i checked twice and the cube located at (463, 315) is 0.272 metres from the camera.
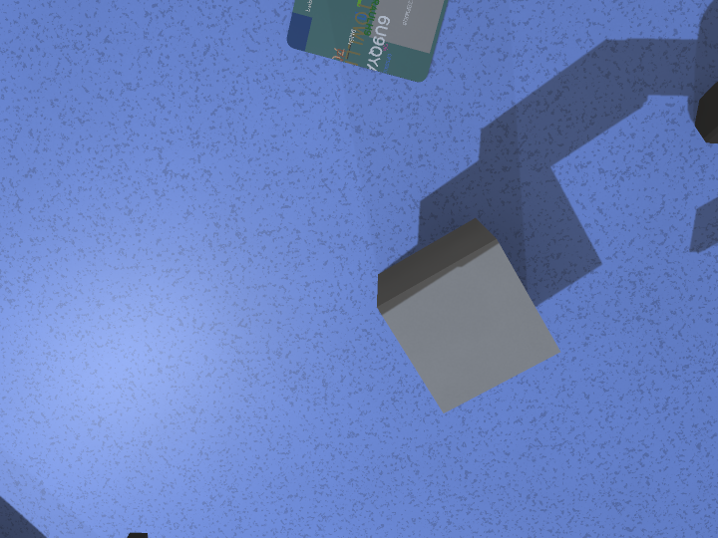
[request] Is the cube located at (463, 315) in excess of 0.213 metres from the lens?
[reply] yes
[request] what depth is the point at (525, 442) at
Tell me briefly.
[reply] That's 0.354 metres.
